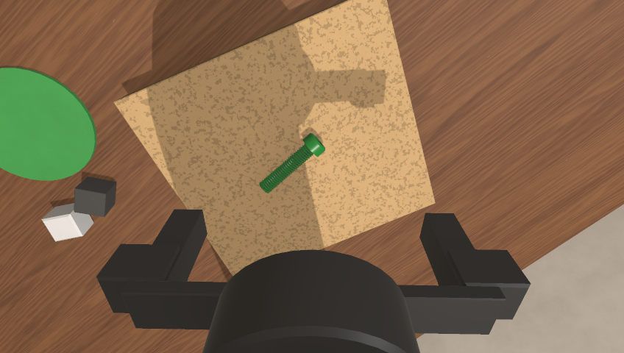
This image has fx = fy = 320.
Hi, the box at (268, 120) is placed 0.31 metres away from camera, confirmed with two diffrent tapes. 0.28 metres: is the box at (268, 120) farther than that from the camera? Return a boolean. True
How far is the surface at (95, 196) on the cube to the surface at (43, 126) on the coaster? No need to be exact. 0.08 metres.
